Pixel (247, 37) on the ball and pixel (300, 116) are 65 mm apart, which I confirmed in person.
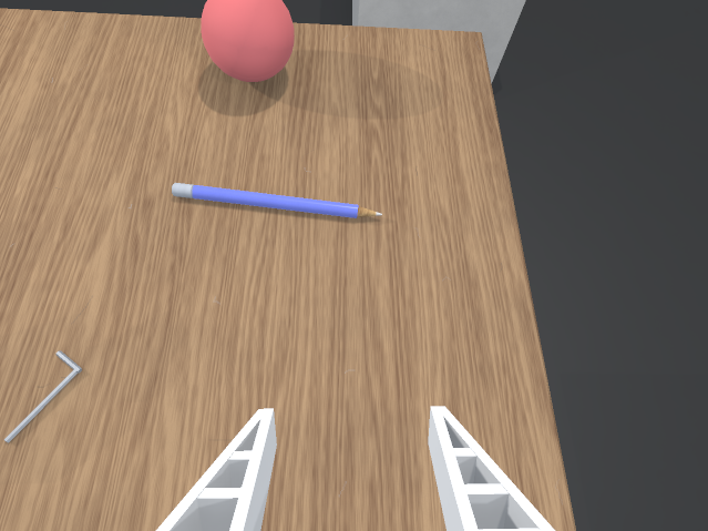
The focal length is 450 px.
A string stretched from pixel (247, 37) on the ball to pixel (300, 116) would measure 65 mm.
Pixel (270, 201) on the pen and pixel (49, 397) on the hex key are 167 mm apart.
